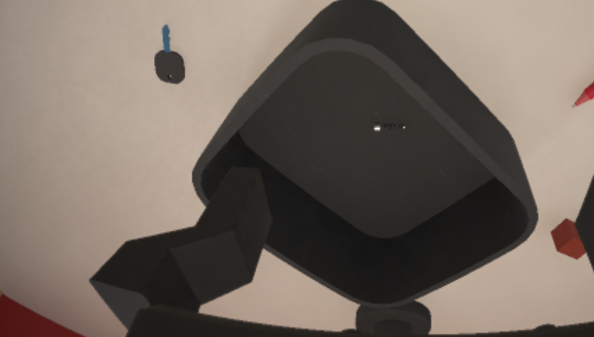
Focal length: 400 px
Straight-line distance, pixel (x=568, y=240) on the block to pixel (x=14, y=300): 48.5 inches.
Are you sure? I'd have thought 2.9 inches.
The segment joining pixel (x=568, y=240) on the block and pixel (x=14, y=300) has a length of 48.5 inches.
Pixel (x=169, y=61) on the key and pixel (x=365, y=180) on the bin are 7.2 inches apart.
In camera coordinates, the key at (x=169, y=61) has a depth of 11.9 inches.
